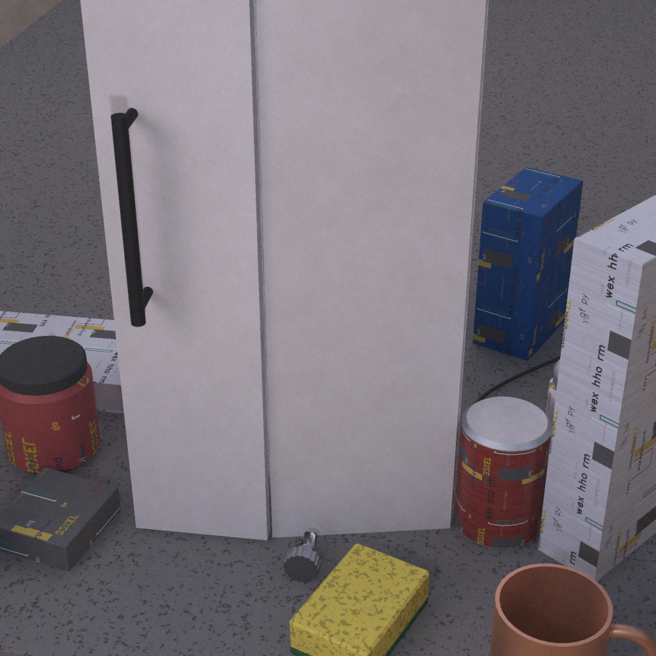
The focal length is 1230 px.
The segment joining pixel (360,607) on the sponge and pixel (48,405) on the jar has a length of 337 millimetres.
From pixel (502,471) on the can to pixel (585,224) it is 645 millimetres.
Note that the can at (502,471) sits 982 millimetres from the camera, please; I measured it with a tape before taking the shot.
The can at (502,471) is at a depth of 982 millimetres.
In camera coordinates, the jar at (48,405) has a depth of 1069 millimetres.
